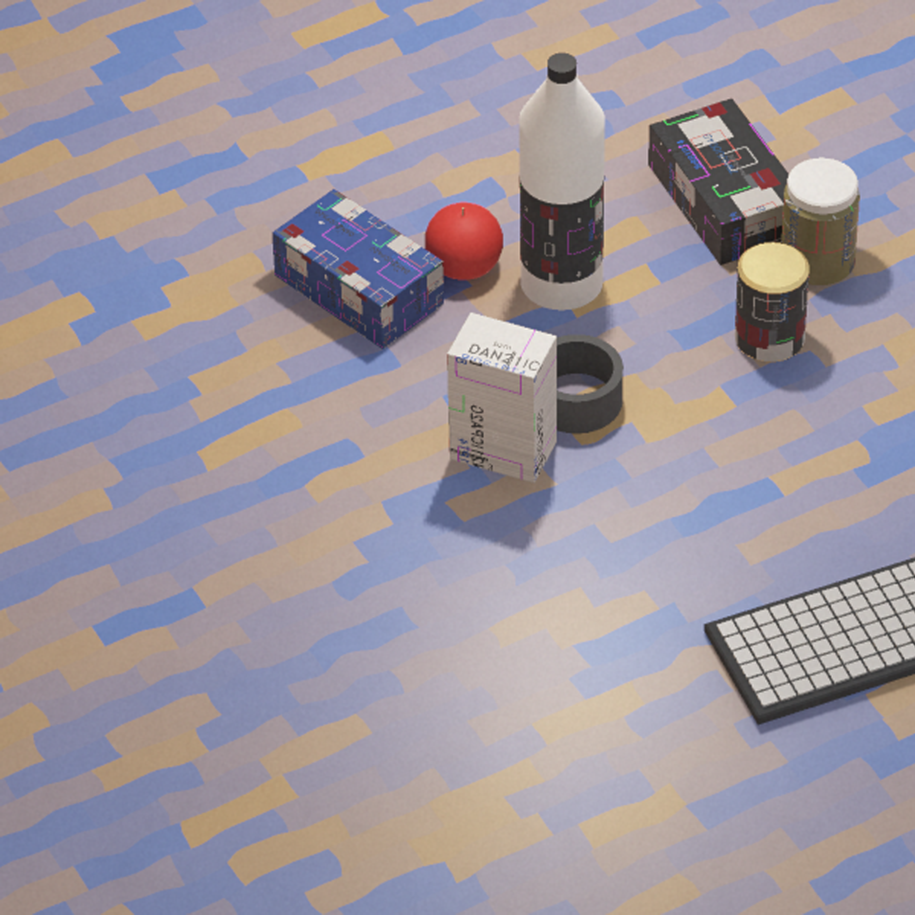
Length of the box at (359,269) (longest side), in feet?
0.6 ft
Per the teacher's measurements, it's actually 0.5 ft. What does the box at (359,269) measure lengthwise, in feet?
0.5 ft
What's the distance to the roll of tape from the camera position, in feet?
12.4 ft
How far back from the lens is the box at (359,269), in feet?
12.4 ft
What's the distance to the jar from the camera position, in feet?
12.5 ft
